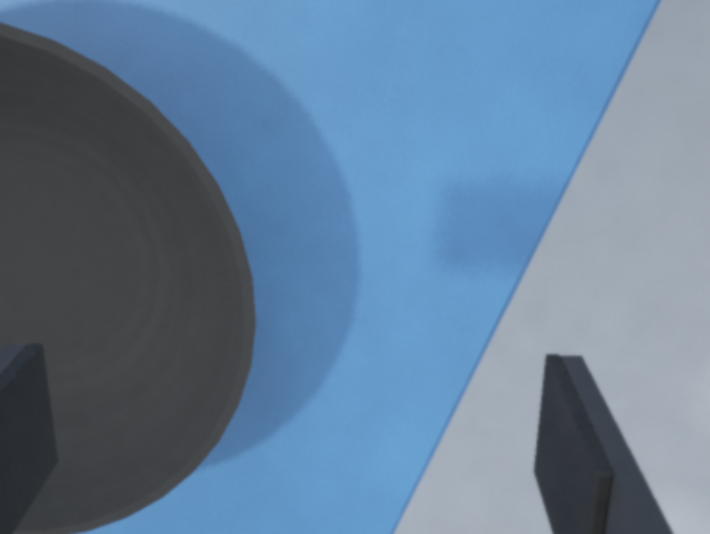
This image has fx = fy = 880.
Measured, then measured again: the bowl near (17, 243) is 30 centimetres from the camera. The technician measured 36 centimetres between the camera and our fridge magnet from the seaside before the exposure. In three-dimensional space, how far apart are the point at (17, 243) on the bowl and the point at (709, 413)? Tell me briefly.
It comes to 117 centimetres.
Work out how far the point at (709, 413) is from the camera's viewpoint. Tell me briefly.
Depth: 127 centimetres.
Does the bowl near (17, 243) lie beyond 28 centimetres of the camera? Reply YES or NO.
YES
